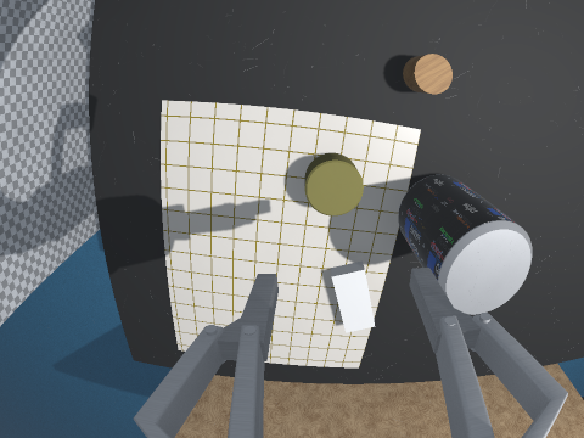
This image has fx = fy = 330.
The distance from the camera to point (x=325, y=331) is 0.344 m.
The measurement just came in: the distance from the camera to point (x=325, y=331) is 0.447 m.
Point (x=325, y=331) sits 0.447 m from the camera.
